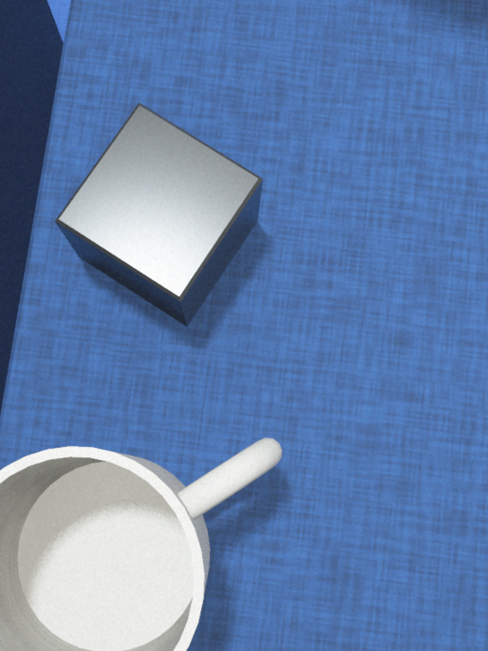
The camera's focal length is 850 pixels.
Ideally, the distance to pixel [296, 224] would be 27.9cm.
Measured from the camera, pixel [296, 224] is 35.8cm away.
